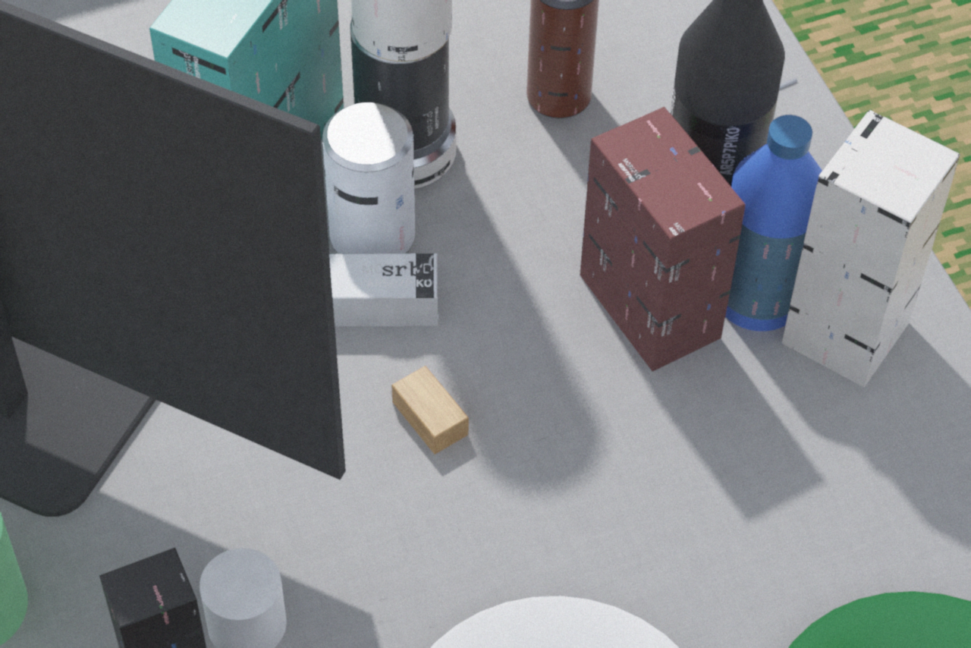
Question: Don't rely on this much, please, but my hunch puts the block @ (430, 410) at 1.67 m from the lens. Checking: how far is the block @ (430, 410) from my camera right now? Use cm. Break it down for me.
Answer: Physical size: about 6.0 cm
Edge pixels: (404, 377), (456, 442)
Size in pixels = sqrt((456 - 404)^2 + (442 - 377)^2) = 83 px
Focal length: about 2130 px
Distance = focal length * physical size / size in pixels = 2130 * 6.0 / 83 = 154.0 cm
